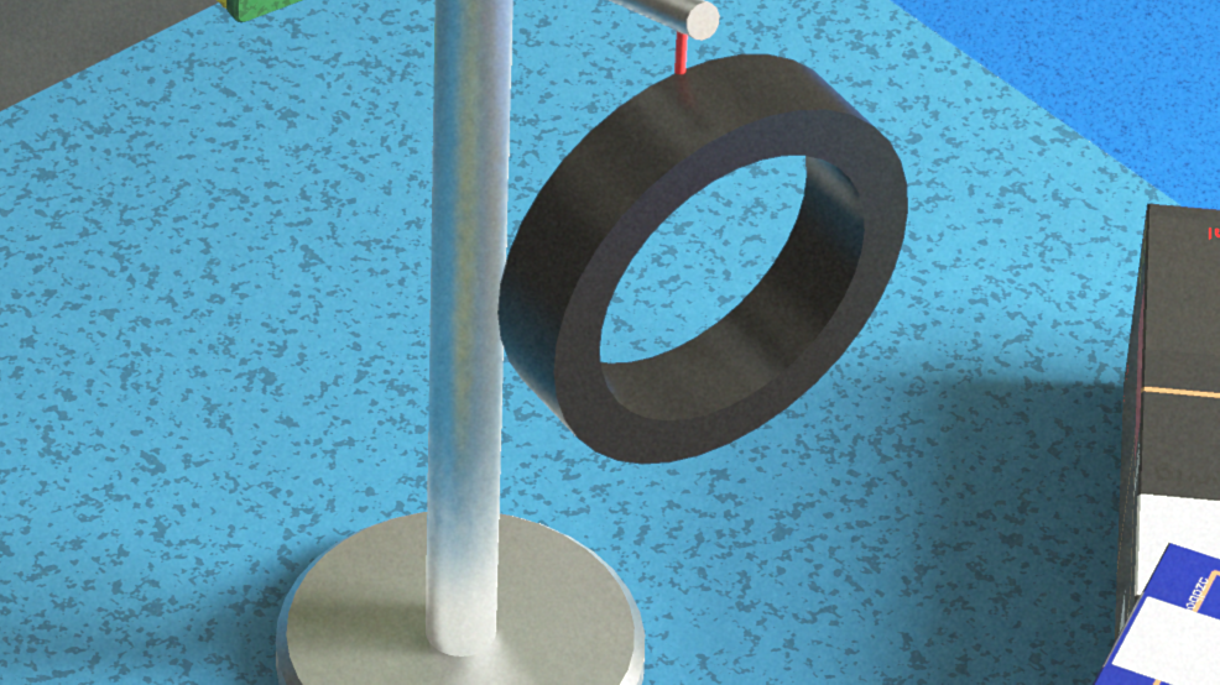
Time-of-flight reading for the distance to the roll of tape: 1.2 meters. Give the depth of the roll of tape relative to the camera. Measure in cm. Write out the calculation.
Distance from the camera ≈ 120.0 cm (your figure)
No estimate is needed, so the answer is 120.0 cm.
